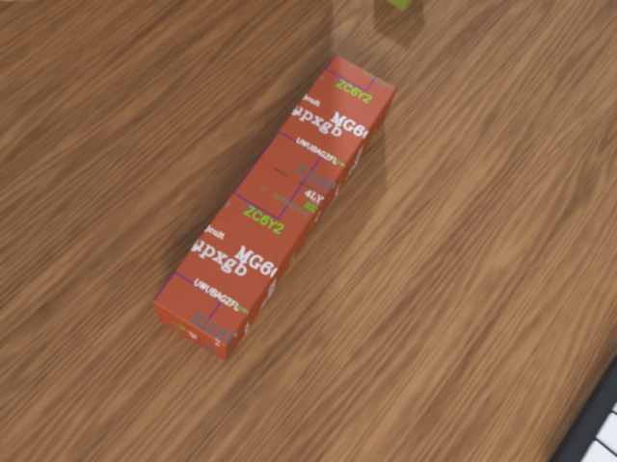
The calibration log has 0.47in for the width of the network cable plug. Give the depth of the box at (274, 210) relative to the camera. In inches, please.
13.6in

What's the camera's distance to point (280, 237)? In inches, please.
13.3in

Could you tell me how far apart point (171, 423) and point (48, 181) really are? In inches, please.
6.4in

